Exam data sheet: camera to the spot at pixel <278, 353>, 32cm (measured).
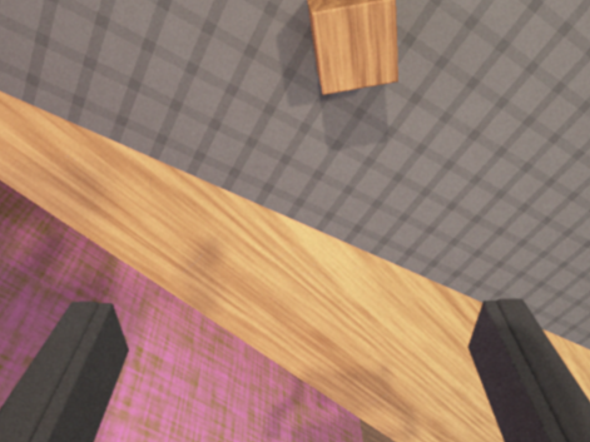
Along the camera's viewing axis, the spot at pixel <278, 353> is 32cm out.
